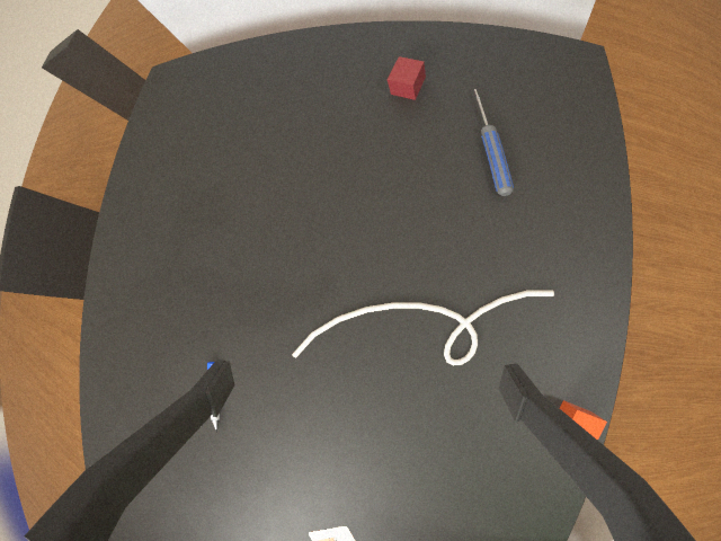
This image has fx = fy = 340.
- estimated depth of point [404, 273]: 13 inches
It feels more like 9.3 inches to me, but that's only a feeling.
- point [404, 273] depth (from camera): 13 inches
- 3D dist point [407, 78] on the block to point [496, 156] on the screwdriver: 5.2 inches
